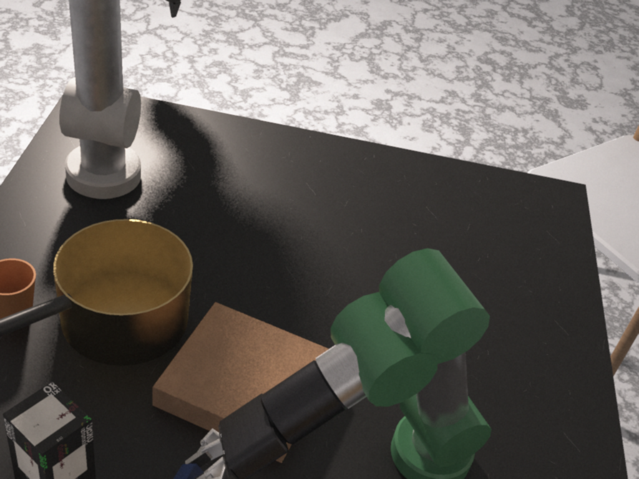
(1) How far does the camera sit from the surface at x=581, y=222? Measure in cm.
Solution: Relative to the camera, the surface at x=581, y=222 sits at a depth of 167.4 cm.
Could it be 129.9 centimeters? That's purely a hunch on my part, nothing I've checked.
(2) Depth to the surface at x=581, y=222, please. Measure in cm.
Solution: Relative to the camera, the surface at x=581, y=222 sits at a depth of 167.4 cm.
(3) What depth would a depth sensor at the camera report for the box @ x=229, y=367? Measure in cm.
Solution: The range from the camera to the box @ x=229, y=367 is 124.2 cm.
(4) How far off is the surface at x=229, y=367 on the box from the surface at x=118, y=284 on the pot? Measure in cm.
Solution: The surface at x=118, y=284 on the pot and the surface at x=229, y=367 on the box are 26.4 cm apart.
